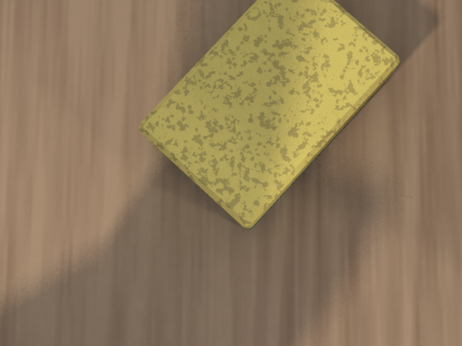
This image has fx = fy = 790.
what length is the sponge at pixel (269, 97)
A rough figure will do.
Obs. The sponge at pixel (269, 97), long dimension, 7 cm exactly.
7 cm

